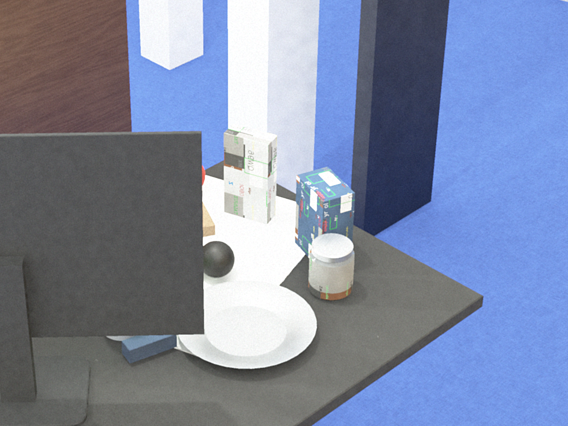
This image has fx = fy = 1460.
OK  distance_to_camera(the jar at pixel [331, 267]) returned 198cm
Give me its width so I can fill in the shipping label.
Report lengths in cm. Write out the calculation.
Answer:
Distance ≈ 198.0 cm (from the question)
Opposite edges: (309, 266), (353, 267)
Apparent span = √((353 − 309)² + (267 − 266)²) = 44 px
Physical span = distance × apparent span ÷ focal length = 198.0 × 44 ÷ 1460 = 6.0 cm
